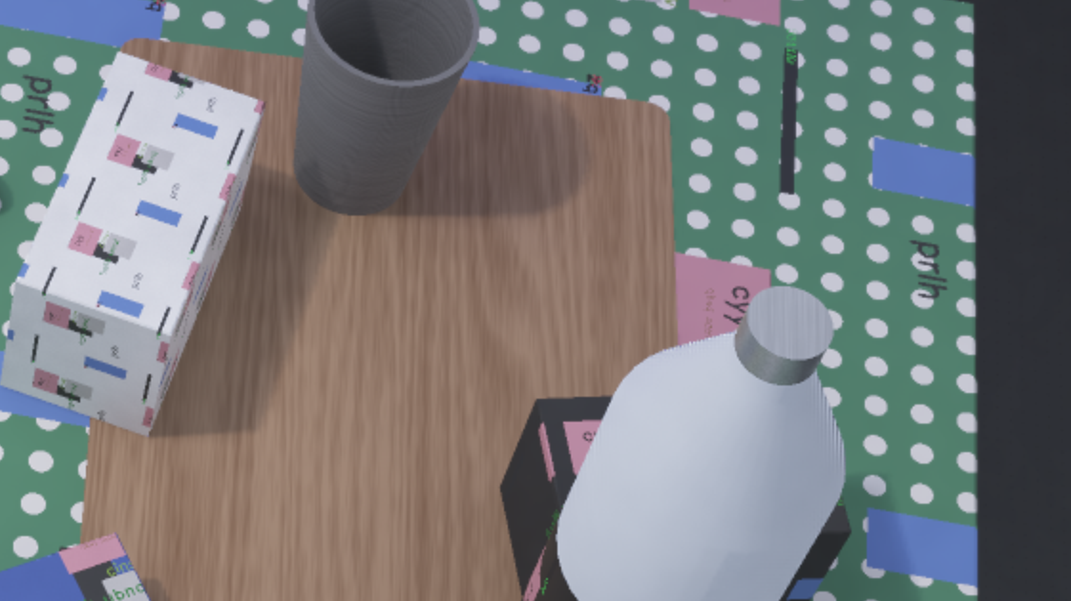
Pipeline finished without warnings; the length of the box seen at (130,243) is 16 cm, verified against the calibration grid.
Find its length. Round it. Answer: 16 cm
